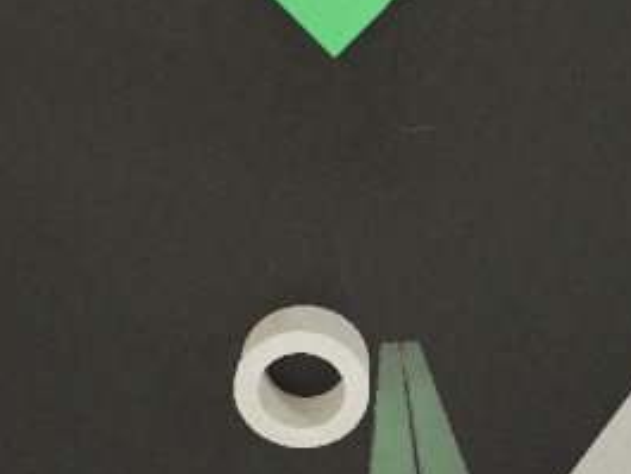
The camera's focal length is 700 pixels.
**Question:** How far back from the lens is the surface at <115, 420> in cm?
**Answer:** 29.4 centimetres.

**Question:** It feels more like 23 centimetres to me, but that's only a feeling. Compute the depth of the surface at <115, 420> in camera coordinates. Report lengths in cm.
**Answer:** 29.4 centimetres.

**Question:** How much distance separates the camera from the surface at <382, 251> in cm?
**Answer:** 25.8 centimetres.

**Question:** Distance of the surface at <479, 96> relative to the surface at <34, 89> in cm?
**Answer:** 15.2 centimetres.

